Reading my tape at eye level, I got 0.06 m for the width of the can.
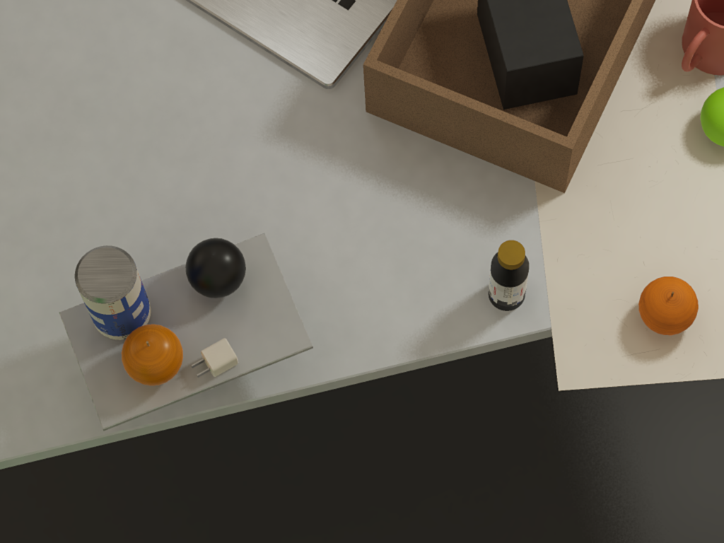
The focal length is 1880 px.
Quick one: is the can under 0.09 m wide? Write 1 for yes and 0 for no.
1

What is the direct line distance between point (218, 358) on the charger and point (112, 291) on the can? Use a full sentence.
The direct distance between point (218, 358) on the charger and point (112, 291) on the can works out to 0.14 m.

